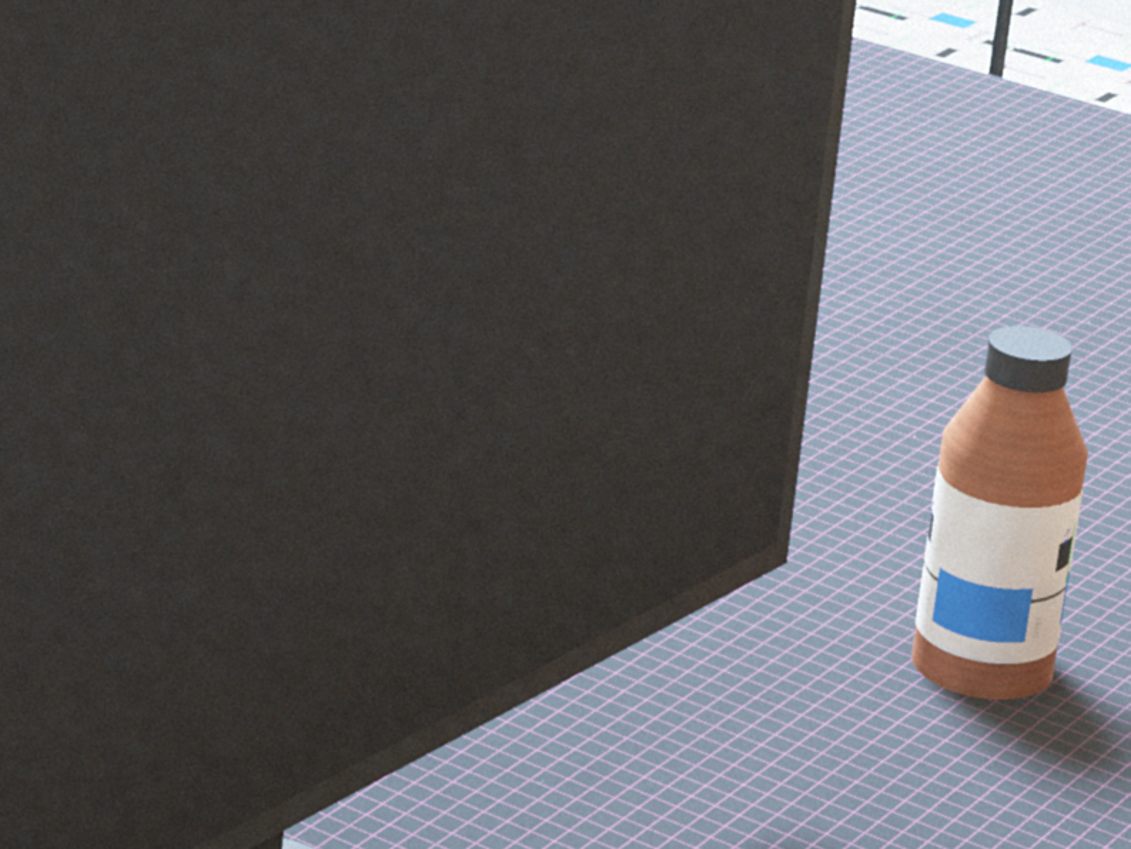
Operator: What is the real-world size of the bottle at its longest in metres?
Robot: It measures roughly 0.14 m.
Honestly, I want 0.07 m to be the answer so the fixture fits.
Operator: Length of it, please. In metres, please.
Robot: My estimate is 0.14 m.
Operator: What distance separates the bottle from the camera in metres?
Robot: Looks like 1.45 m.
